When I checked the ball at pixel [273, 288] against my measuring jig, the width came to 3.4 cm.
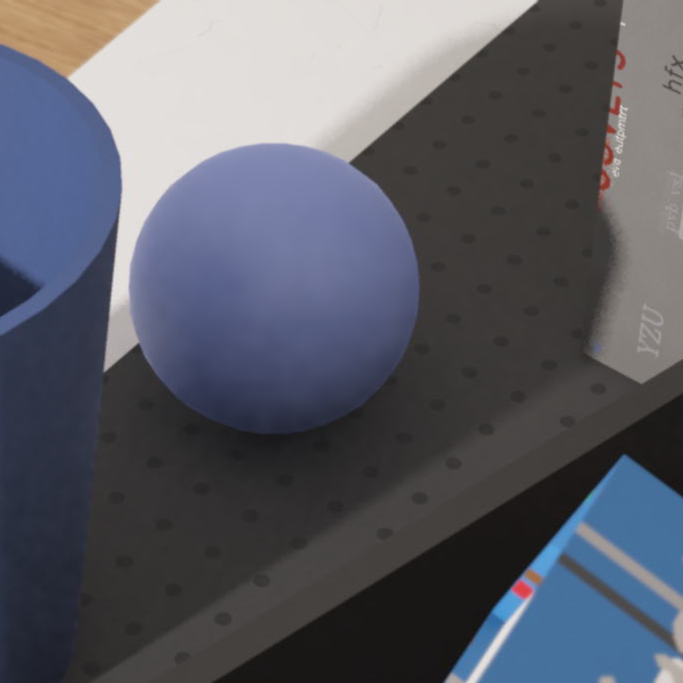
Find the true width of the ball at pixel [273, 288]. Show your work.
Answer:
Real size ≈ 3.4 cm (given)
So the width is 3.4 cm.
